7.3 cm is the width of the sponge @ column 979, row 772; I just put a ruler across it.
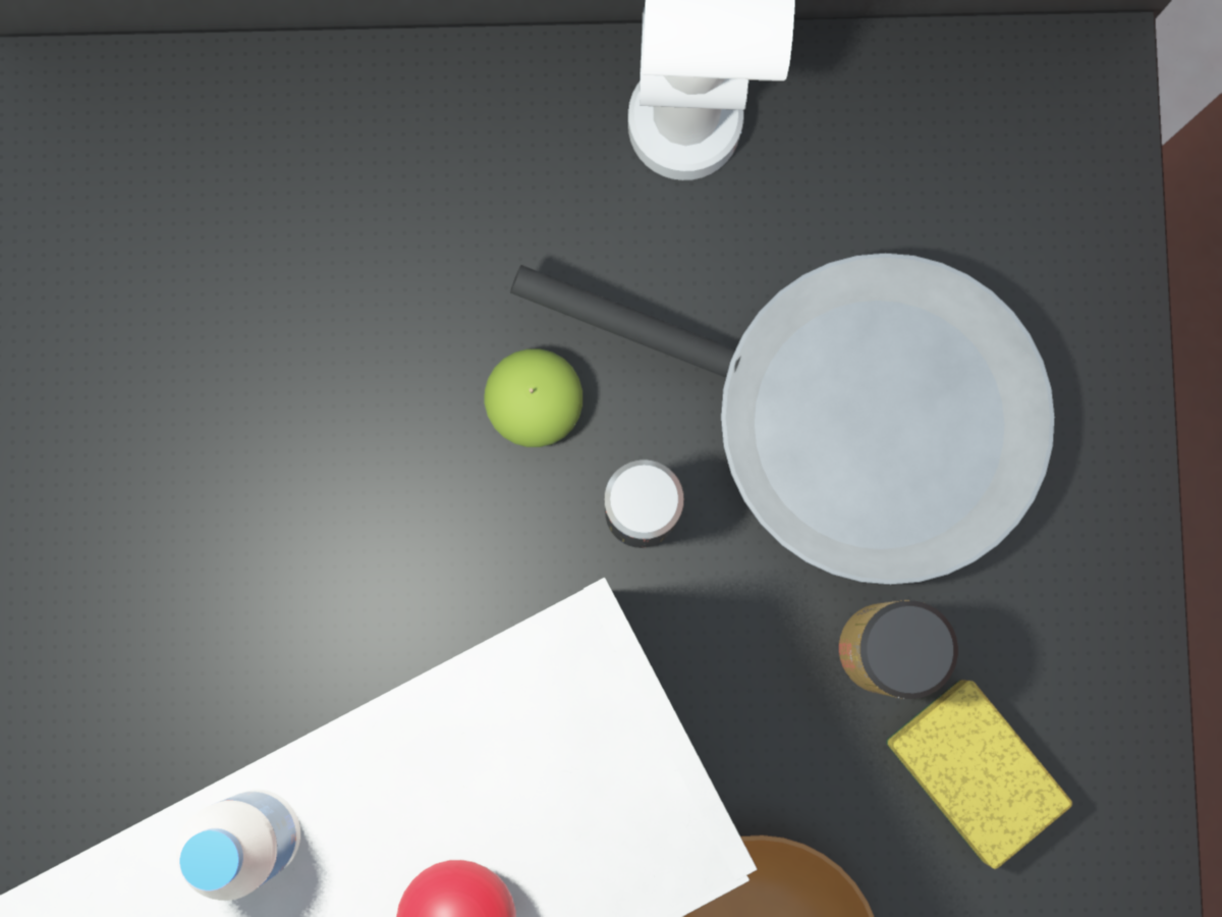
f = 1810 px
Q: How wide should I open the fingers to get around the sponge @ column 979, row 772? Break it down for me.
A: True size = 7.3 cm (from the question)
There's nothing to calculate: the width is 7.3 cm.
